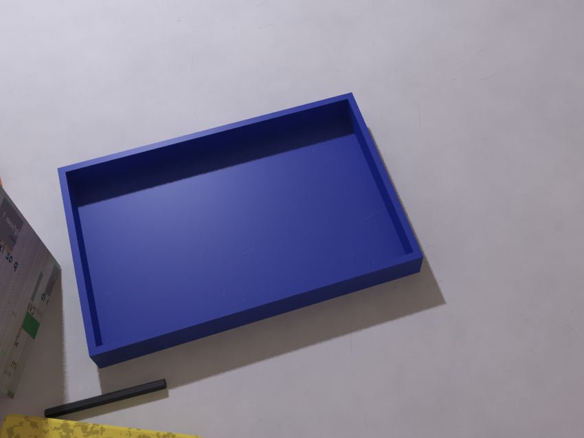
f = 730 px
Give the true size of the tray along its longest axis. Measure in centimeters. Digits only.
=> 20.4
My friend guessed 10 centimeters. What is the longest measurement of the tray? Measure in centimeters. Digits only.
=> 20.4
